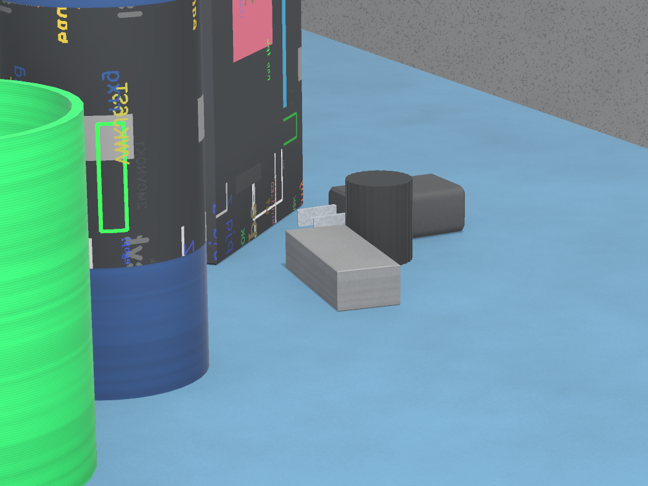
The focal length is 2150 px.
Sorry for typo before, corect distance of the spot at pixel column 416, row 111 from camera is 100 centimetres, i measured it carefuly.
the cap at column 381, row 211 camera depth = 74.6 centimetres
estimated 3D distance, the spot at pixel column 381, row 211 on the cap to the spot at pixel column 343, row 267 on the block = 5 centimetres
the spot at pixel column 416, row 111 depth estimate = 100 centimetres
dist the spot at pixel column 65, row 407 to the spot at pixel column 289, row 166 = 28.4 centimetres
